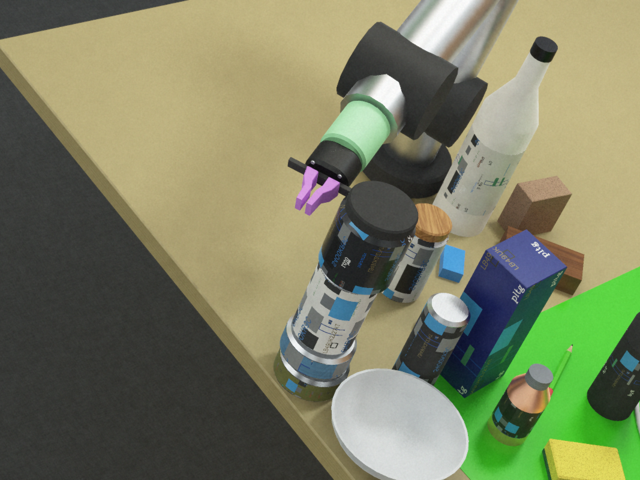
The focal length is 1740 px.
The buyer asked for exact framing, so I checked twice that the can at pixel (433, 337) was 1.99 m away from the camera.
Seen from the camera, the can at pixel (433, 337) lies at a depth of 1.99 m.
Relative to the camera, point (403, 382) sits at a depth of 2.03 m.
